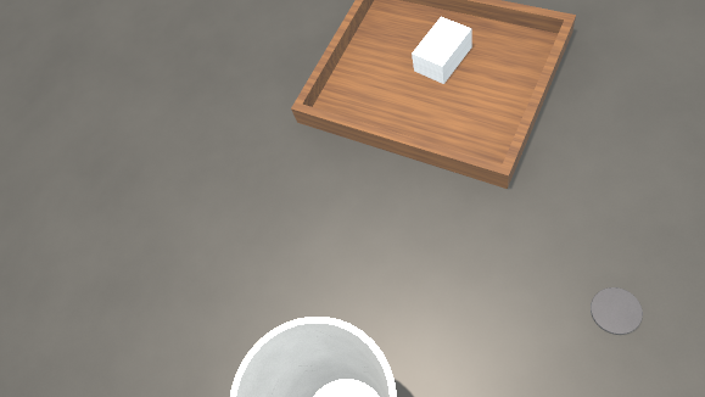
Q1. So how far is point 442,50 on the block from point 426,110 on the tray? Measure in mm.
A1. About 40 millimetres.

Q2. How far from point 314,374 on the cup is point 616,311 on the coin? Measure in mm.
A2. About 163 millimetres.

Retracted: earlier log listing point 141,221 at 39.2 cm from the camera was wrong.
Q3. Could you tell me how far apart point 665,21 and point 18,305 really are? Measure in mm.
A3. About 468 millimetres.

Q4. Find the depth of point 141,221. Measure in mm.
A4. About 400 millimetres.

